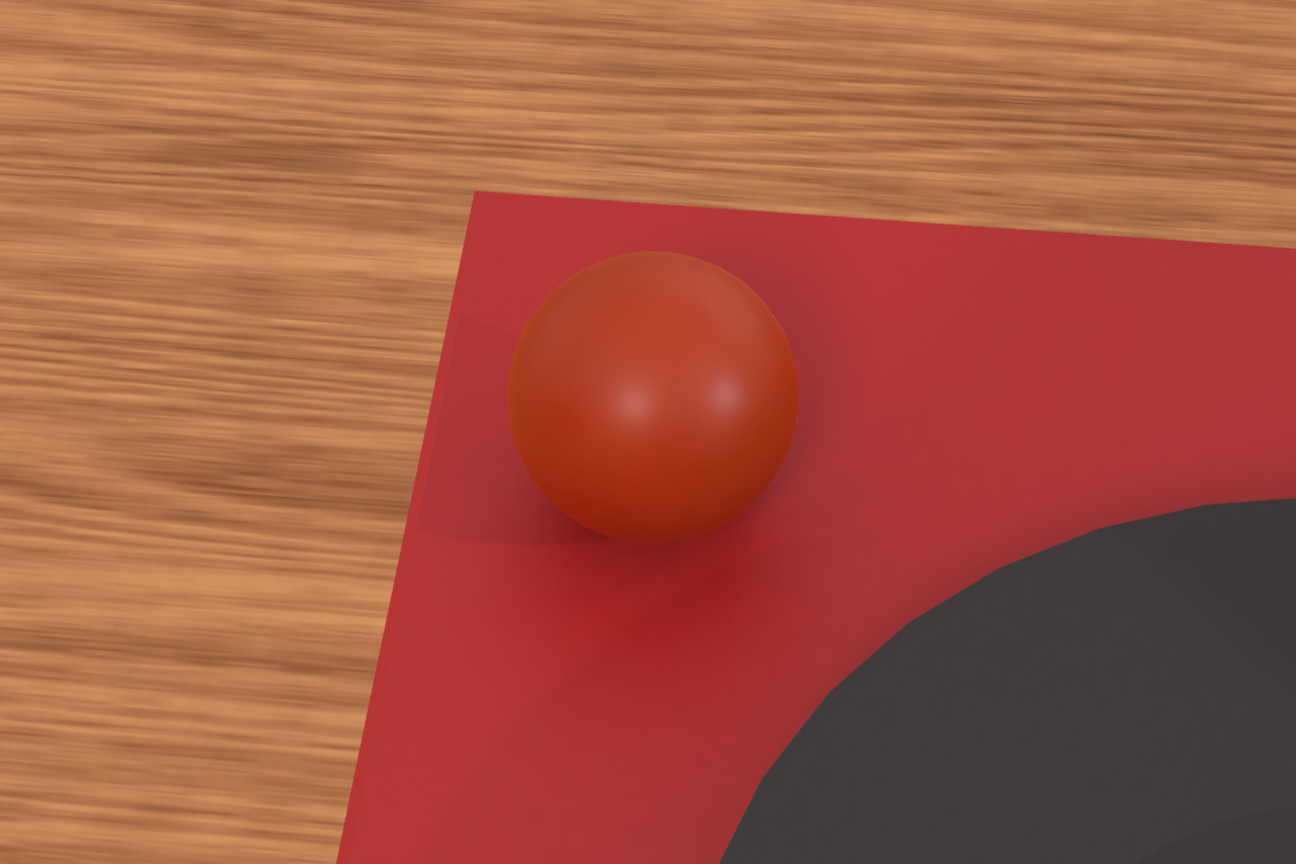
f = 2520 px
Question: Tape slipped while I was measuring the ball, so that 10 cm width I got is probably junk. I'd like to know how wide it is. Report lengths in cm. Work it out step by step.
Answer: Depth ~ 33.7 cm
Opposite edges: (507, 397), (798, 397)
Span in pixels = 798 - 507 = 291 px
Physical span = depth * span in pixels / focal length = 33.7 * 291 / 2520 = 3.9 cm
